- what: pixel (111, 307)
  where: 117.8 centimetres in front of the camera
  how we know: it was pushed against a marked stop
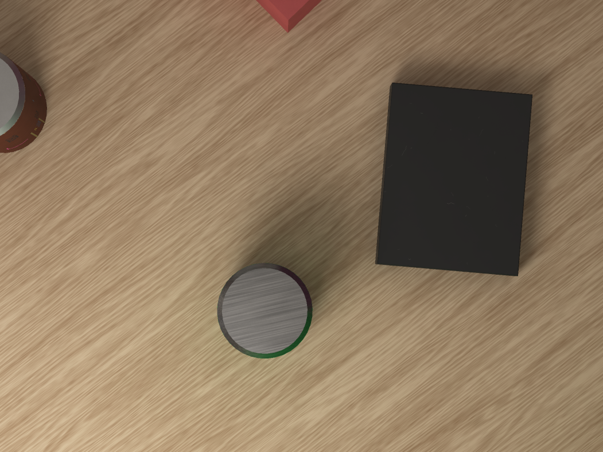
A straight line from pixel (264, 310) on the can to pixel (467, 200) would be 20.8 centimetres long.
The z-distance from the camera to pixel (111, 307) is 117.8 centimetres.
